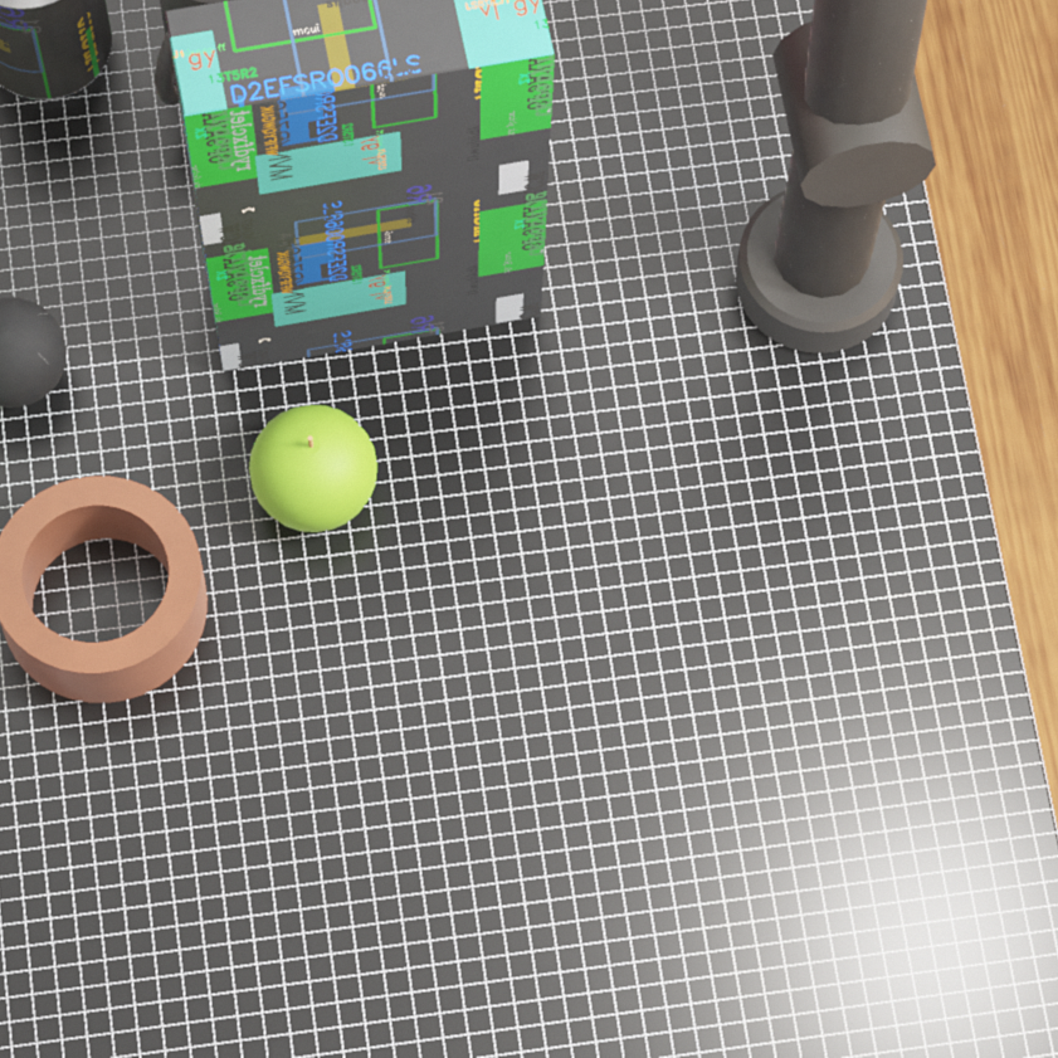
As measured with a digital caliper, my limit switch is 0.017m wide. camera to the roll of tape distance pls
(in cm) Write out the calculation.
Real size ≈ 10.7 cm
Endpoints: (0, 620), (199, 558)
Apparent size = √((199 − 0)² + (620 − 558)²) = 208 px
Focal length ≈ 3500 px
Depth = focal length × real size ÷ apparent size = 3500 × 10.7 ÷ 208 = 180.0 cm
